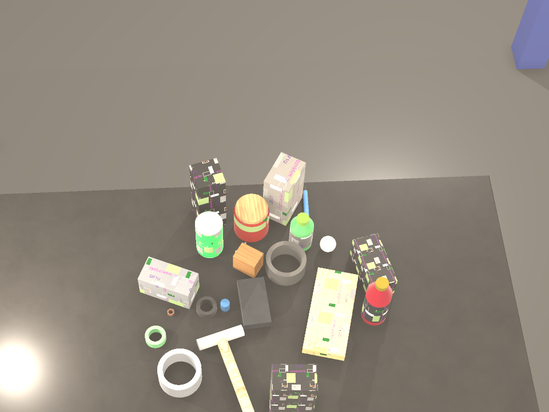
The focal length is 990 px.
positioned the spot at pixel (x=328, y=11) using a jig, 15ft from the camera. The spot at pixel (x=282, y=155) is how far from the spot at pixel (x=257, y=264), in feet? The 3D distance between the spot at pixel (x=257, y=264) and the spot at pixel (x=282, y=155) comes to 1ft.
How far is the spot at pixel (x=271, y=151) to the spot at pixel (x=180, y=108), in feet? The vector from the spot at pixel (x=271, y=151) to the spot at pixel (x=180, y=108) has a length of 1.5ft.
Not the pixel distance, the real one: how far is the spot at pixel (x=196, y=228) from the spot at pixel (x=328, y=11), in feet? Between the spot at pixel (x=196, y=228) and the spot at pixel (x=328, y=11), the distance is 7.3ft.
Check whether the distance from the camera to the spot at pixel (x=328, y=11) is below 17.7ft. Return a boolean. True
